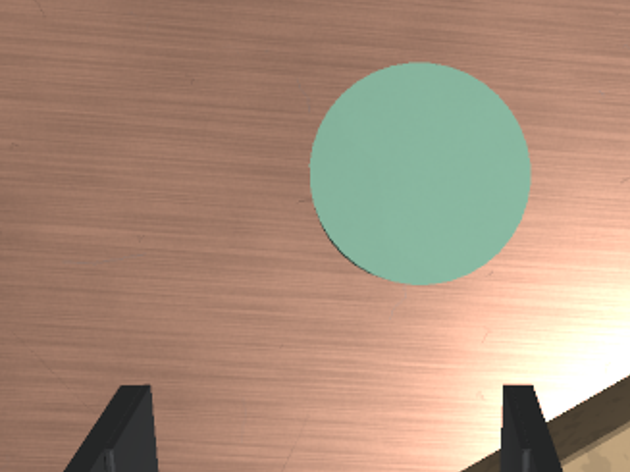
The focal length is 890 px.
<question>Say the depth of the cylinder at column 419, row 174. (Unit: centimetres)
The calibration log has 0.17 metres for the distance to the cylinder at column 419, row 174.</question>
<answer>17 cm</answer>
